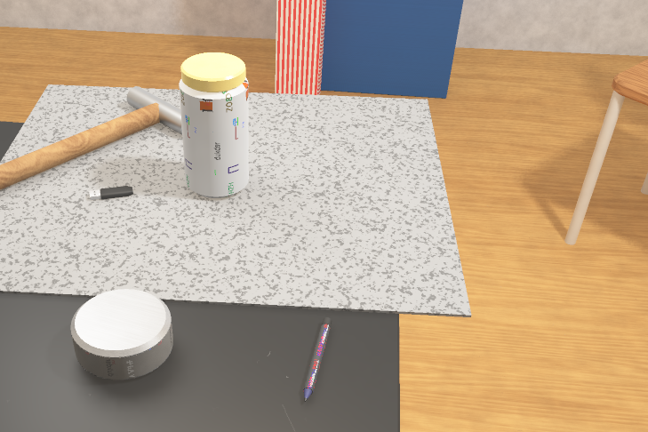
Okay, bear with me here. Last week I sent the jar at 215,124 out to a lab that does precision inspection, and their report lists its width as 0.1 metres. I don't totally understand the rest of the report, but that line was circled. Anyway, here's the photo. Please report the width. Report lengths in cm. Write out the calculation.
Physical size ~ 10.0 cm (as stated)
There's nothing to calculate: the width is 10.0 cm.
